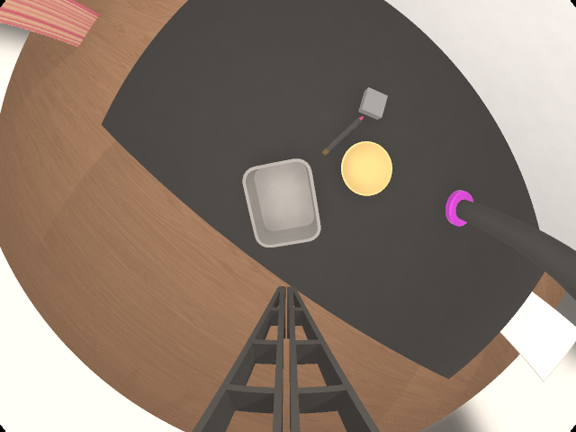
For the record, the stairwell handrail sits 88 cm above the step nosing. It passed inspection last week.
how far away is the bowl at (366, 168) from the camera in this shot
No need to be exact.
Approximately 43 cm
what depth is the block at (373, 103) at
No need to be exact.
Approximately 38 cm
